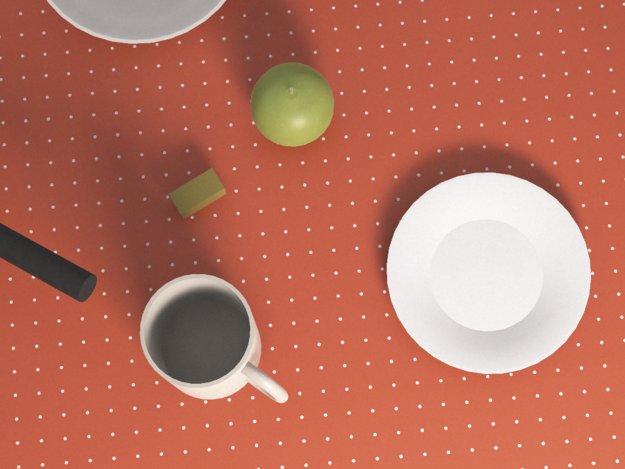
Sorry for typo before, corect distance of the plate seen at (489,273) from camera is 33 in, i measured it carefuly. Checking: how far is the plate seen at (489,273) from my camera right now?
33 in

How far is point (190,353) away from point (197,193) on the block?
approx. 4 in

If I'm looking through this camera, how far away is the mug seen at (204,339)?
approx. 32.7 in

